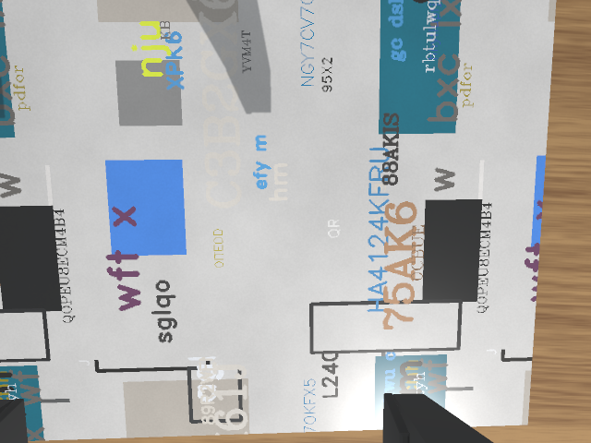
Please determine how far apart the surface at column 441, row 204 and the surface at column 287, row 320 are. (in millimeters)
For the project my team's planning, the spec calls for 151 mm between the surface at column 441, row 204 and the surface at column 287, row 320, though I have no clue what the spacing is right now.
I get 77 mm.
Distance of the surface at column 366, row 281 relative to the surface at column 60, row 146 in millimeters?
About 129 mm apart.
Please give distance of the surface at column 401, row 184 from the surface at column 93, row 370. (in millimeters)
It's about 145 mm.
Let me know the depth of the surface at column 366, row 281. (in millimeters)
It's roughly 197 mm from the lens.
